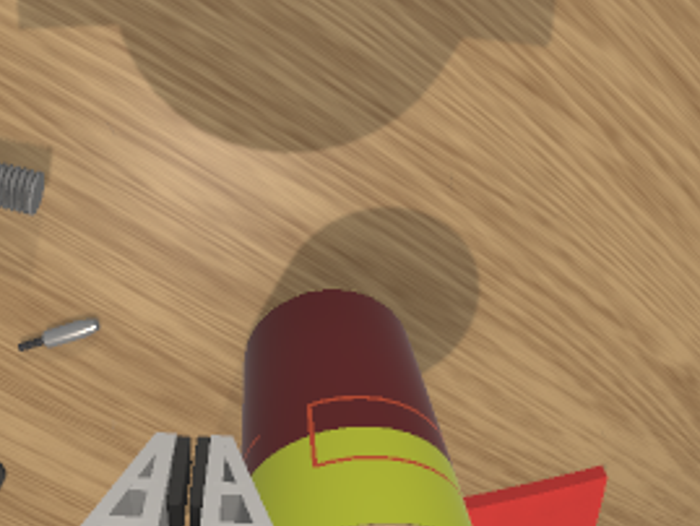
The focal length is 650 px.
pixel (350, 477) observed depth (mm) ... 155
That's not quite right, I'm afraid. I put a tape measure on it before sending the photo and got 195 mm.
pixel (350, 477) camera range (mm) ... 195
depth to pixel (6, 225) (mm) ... 274
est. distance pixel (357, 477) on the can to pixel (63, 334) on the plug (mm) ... 176
